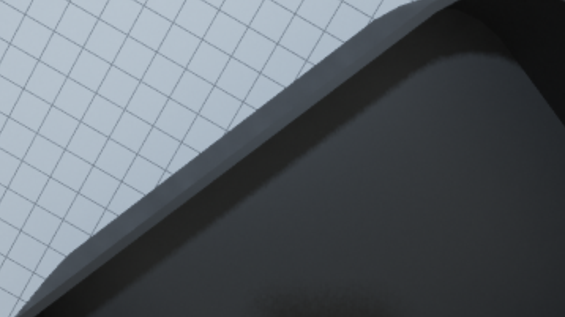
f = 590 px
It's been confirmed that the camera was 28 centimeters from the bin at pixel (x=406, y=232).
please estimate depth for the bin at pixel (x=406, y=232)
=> 28 centimeters.
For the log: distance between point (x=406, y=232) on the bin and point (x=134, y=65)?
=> 14.4 centimeters.
